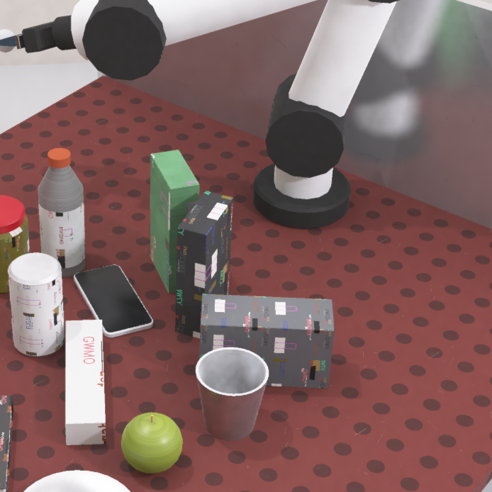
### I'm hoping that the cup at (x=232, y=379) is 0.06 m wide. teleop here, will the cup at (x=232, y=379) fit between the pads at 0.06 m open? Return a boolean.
False

